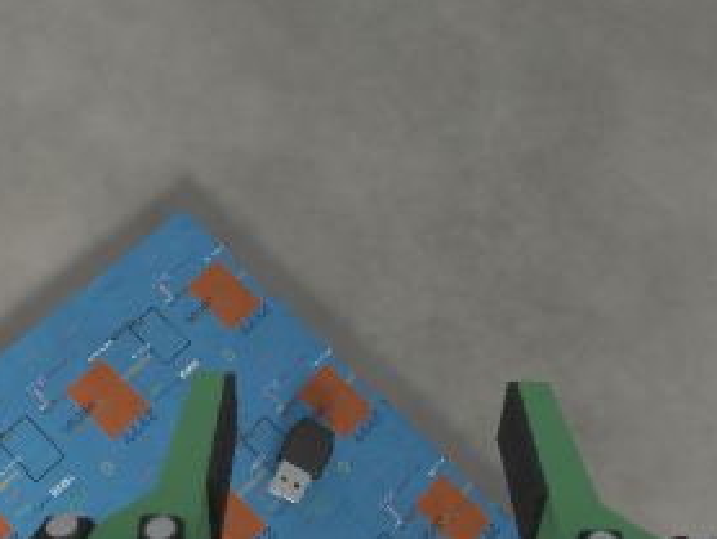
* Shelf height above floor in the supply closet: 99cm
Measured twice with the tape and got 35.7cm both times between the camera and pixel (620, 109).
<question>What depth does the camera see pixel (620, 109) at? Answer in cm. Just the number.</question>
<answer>35.7</answer>
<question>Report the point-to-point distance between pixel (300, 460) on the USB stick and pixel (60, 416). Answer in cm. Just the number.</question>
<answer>7.3</answer>
